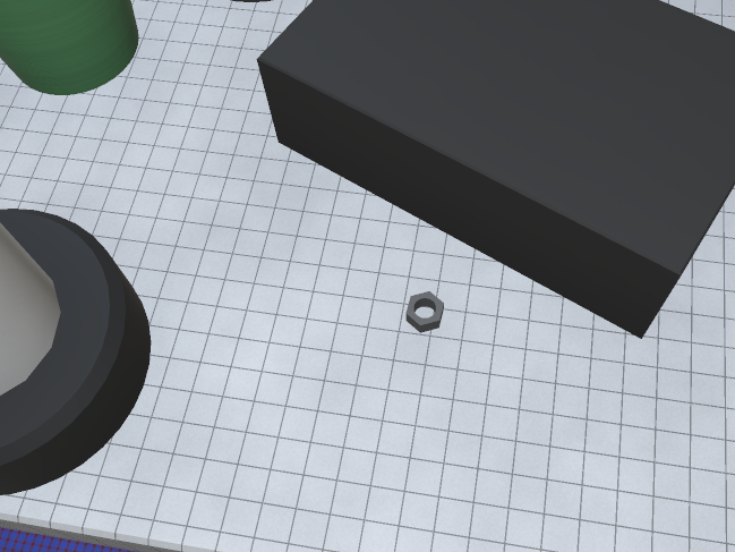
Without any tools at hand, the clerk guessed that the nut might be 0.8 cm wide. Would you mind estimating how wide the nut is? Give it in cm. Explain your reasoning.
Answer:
Depth ~ 28.6 cm
Endpoints: (408, 308), (441, 316)
Apparent size = sqrt((441 - 408)**2 + (316 - 308)**2) = 34 px
Focal length ~ 760 px
True size = depth * apparent size / focal length = 28.6 * 34 / 760 = 1.3 cm
